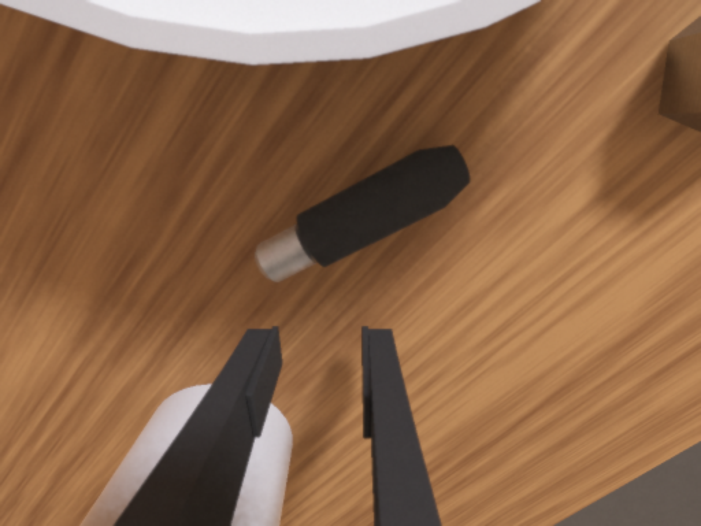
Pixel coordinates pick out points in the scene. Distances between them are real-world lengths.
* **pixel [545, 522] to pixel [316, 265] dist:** 14.8 centimeters.
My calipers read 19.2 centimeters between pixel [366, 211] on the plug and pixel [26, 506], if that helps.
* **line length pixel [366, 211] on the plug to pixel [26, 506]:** 19.2 centimeters.
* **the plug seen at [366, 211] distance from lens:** 7.8 centimeters.
